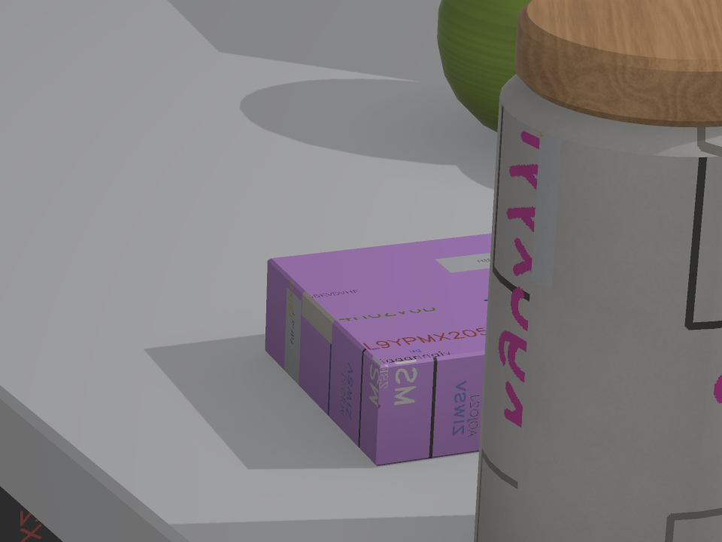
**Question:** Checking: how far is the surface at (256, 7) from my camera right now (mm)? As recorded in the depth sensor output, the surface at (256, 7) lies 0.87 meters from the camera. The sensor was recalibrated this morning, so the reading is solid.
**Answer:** 870 millimeters

